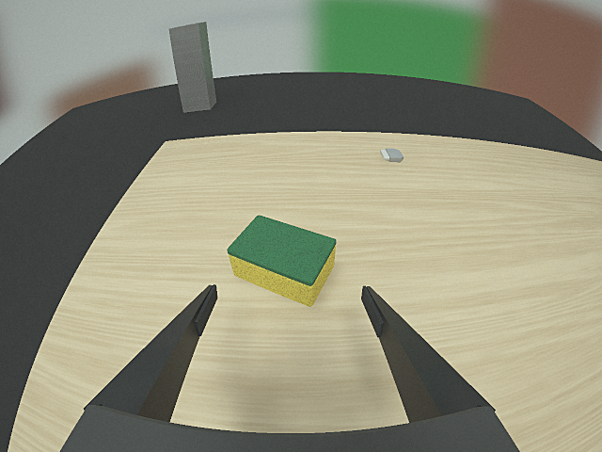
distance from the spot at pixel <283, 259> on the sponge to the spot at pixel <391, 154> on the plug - 0.29 m.
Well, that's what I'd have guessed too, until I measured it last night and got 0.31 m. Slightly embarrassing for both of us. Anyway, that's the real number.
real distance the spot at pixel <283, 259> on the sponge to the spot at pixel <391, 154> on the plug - 0.31 m.
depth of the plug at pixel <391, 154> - 0.47 m.
